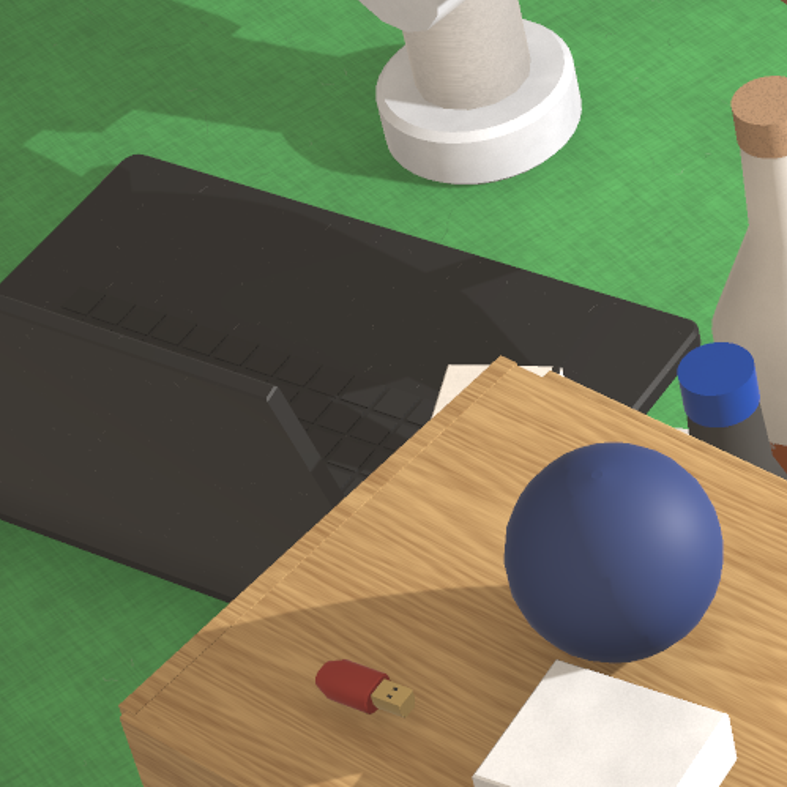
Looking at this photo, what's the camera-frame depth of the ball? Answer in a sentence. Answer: The ball sits about 4 ft away.
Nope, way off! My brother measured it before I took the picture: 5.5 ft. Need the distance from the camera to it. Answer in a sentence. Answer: It's 5.5 ft away.
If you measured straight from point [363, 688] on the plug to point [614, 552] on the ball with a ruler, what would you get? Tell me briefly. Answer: 0.5 ft
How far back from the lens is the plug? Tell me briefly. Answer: 5.7 ft.
